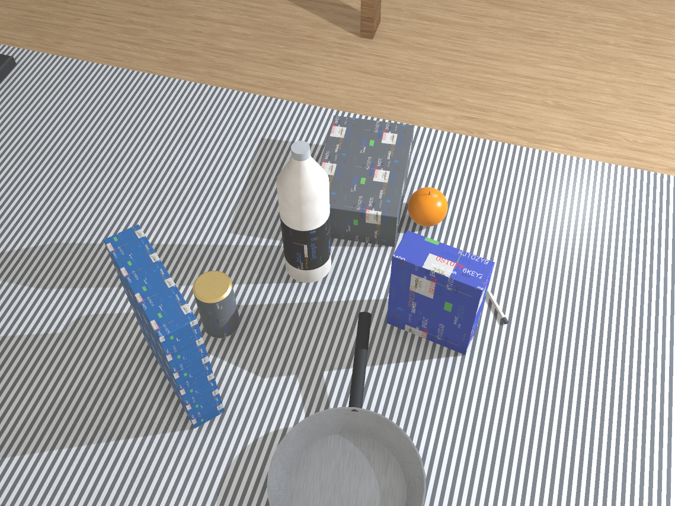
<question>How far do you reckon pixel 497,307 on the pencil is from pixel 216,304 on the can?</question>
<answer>About 50.6 cm</answer>
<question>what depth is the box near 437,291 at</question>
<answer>About 117.7 cm</answer>
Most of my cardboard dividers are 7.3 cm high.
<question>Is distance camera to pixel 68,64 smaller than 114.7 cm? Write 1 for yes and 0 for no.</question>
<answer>0</answer>
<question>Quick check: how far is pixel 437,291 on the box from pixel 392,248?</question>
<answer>About 26.5 cm</answer>
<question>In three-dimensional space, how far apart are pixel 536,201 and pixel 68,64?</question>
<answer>About 114.9 cm</answer>
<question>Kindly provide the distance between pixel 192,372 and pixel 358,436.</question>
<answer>About 29.8 cm</answer>
